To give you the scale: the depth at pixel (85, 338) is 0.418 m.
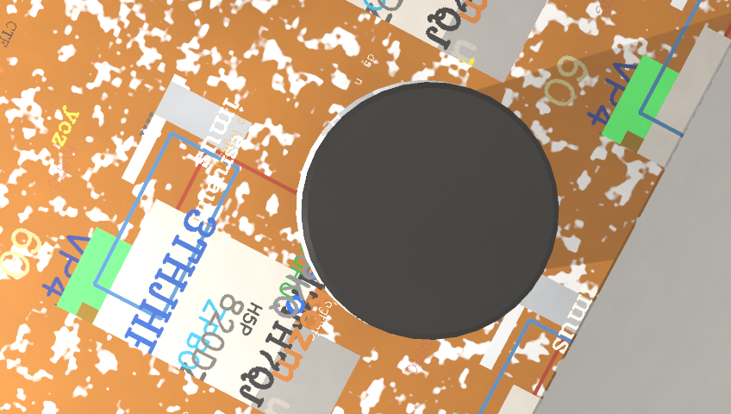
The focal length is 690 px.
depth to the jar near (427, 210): 0.253 m
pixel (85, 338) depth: 0.418 m
